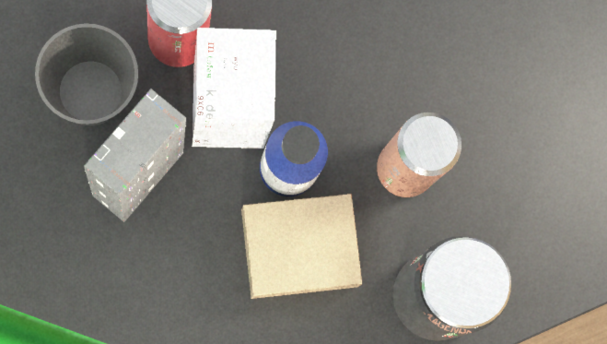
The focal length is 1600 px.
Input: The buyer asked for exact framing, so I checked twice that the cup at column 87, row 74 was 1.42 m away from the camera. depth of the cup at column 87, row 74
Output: 1.42 m
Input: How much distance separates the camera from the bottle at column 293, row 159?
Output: 1.3 m
